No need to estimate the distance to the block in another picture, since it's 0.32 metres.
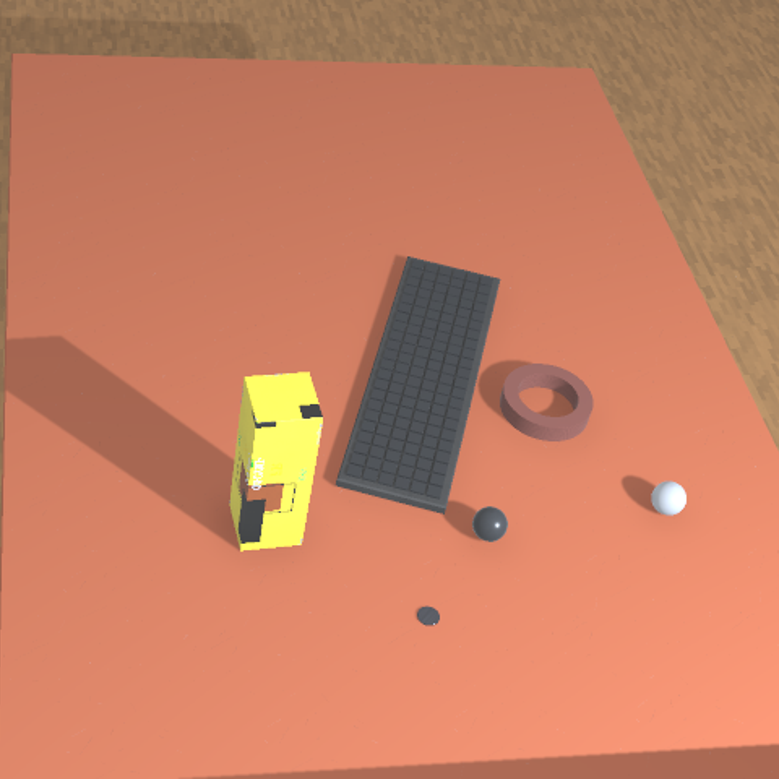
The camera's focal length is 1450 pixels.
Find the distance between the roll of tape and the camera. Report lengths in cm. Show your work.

True span ≈ 10.7 cm
Endpoints: (504, 388), (587, 416)
Span in the image = √((587 - 504)² + (416 - 388)²) = 88 px
Distance from the camera = focal length × true span / span in the image = 1450 × 10.7 / 88 = 176.3 cm
